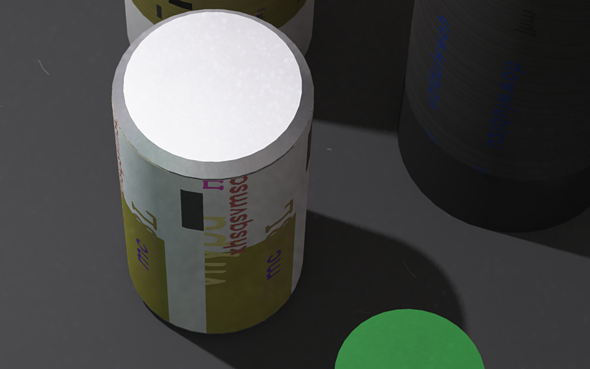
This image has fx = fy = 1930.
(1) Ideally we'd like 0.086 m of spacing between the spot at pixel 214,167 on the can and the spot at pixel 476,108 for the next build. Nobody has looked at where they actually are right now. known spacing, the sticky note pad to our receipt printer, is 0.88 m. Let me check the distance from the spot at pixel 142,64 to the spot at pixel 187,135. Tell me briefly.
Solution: Around 0.031 m, point to point.
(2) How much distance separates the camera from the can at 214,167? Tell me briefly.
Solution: The can at 214,167 sits about 0.612 m away.
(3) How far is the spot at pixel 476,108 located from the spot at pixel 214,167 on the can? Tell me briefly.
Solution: 0.112 m
